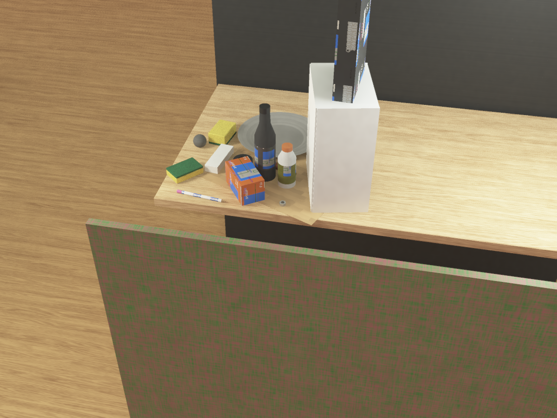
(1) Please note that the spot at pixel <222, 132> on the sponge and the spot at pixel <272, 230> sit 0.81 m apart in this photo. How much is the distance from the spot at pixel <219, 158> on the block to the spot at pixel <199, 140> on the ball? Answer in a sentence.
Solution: The direct distance between the spot at pixel <219, 158> on the block and the spot at pixel <199, 140> on the ball works out to 0.11 m.
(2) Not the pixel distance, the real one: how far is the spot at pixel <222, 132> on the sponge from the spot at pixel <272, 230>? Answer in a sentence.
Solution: A straight line from the spot at pixel <222, 132> on the sponge to the spot at pixel <272, 230> would be 0.81 m long.
